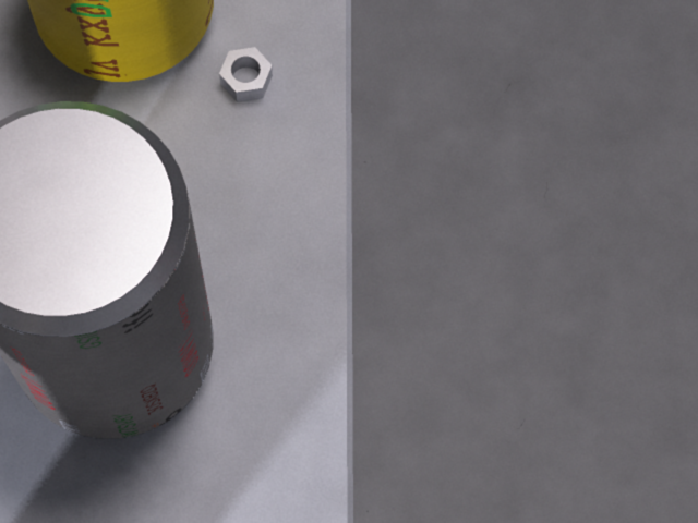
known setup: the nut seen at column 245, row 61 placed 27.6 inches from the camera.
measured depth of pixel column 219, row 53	27.9 inches
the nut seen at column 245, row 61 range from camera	27.6 inches
